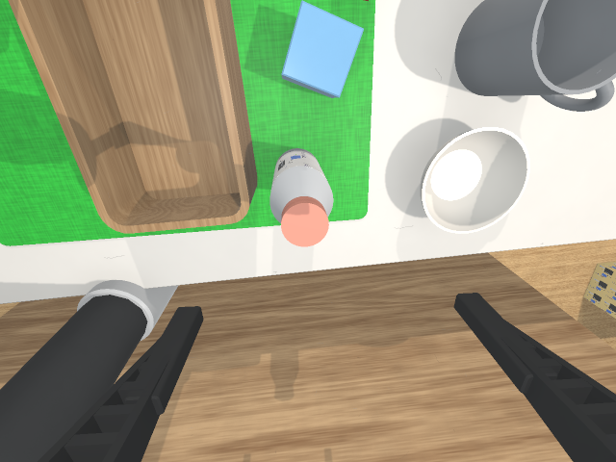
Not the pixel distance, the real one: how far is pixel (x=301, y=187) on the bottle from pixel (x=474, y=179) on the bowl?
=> 24 cm
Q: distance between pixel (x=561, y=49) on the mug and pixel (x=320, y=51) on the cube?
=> 22 cm
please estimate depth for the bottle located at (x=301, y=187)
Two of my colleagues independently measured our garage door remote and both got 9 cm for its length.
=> 19 cm
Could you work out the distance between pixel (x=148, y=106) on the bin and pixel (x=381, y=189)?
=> 26 cm
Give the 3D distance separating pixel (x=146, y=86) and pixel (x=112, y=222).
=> 13 cm
